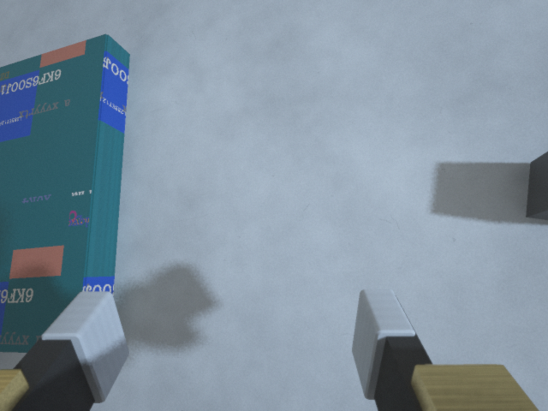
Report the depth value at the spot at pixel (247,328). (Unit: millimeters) 163 mm
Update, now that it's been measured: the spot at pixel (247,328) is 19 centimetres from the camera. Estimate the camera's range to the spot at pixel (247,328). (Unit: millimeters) 190 mm
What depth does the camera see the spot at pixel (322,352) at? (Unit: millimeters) 174 mm
